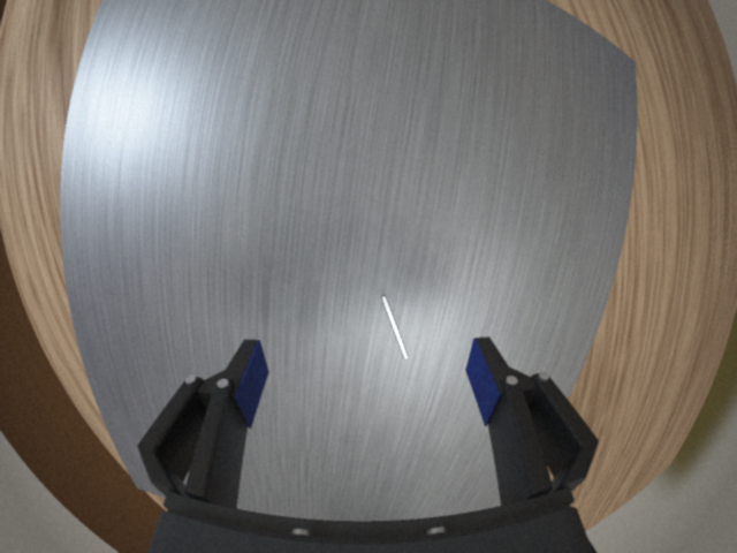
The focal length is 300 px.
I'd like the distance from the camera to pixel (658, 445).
That's 33.2 cm.

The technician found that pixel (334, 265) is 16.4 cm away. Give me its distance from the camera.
The answer is 16.4 cm.

